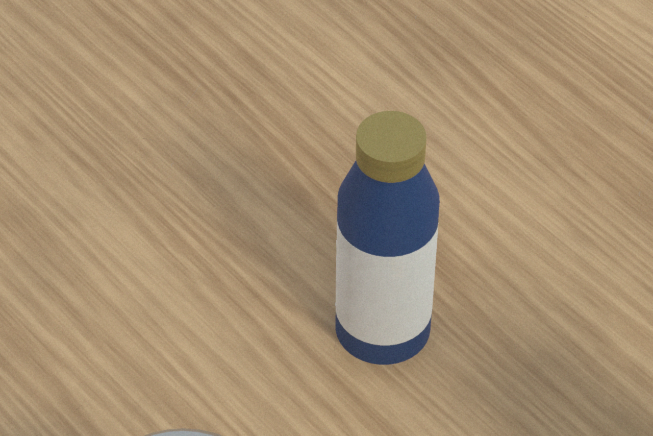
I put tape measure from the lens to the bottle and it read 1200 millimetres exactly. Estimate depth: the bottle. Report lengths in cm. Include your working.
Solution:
Distance from the camera ≈ 120.0 cm (from the question)
No estimate is needed, so the answer is 120.0 cm.
